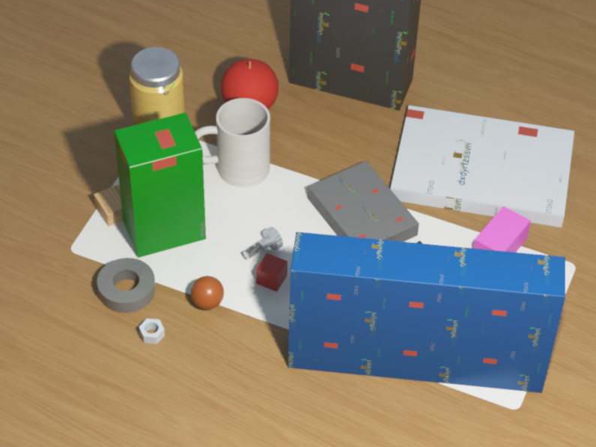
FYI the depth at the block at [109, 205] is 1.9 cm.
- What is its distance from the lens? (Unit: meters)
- It looks closer to 1.94 m, so I'd double-check that 1.9 cm.
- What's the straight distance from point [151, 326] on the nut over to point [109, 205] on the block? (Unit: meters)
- 0.18 m
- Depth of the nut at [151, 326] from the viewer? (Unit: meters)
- 1.84 m
